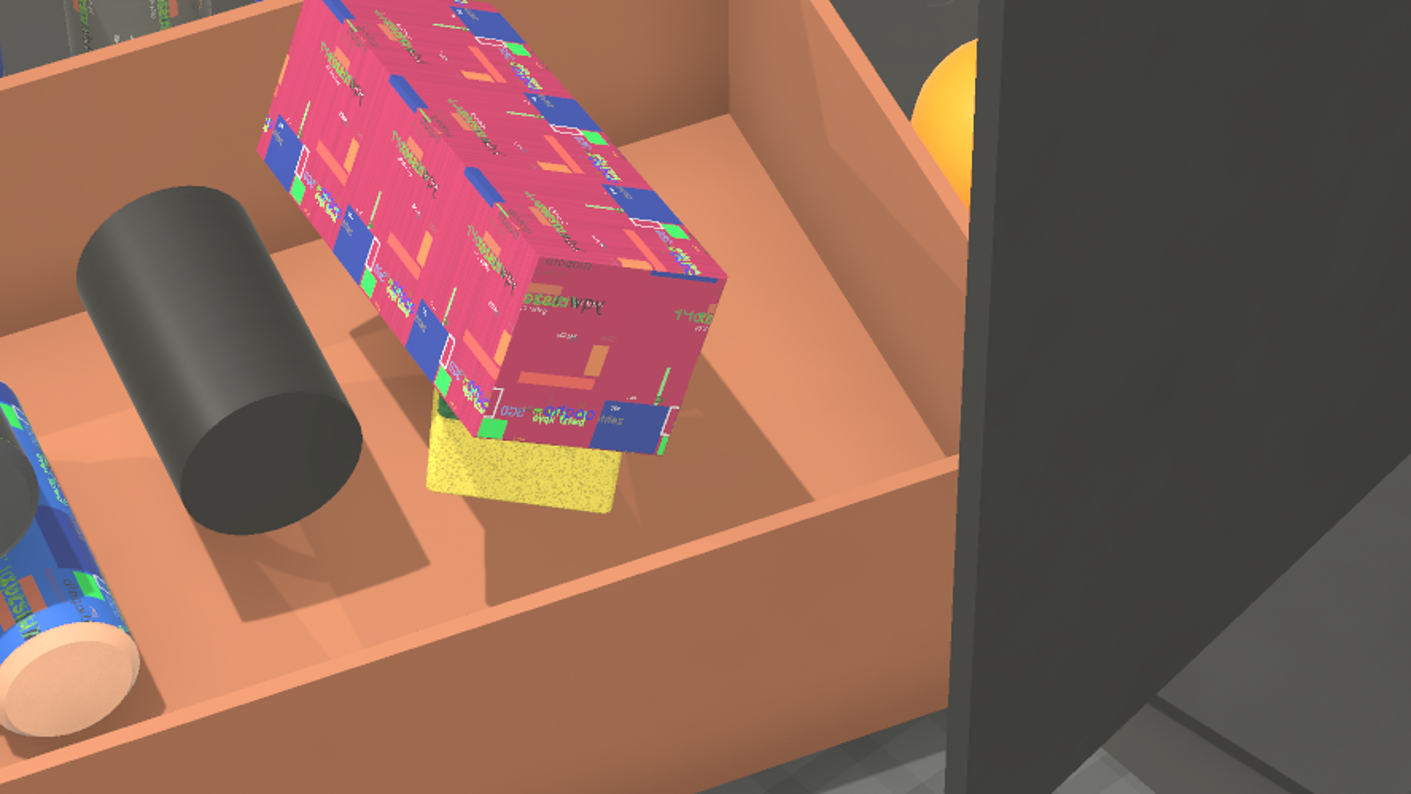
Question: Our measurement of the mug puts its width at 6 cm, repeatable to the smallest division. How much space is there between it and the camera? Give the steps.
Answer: Real size ≈ 6.0 cm (from the question)
Opposite edges: (132, 402), (303, 317)
Size in pixels = √((303 − 132)² + (402 − 317)²) = 191 px
Focal length ≈ 5320 px
Depth = focal length × real size / size in pixels = 5320 × 6.0 / 191 = 167.1 cm
